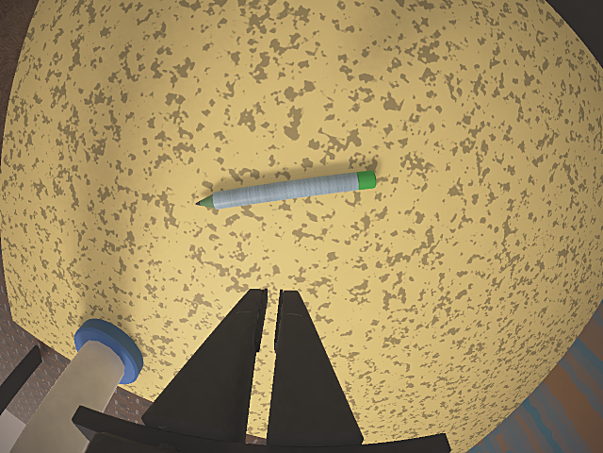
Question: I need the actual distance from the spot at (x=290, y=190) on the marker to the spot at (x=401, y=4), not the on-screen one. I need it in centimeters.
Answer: 17.1

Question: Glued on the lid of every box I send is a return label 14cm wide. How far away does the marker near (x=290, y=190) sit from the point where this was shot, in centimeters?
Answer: 20.9

